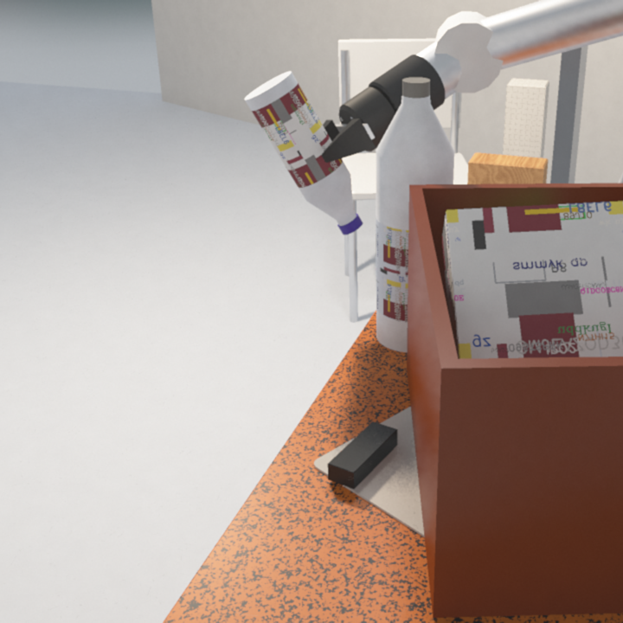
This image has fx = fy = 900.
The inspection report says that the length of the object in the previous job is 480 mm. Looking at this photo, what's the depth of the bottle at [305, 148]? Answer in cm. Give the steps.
Physical size ≈ 21.4 cm
Edges: (266, 82), (355, 230)
Apparent size = √((355 - 266)² + (230 - 82)²) = 173 px
Distance = focal length · physical size / apparent size = 900 · 21.4 / 173 = 111.3 cm
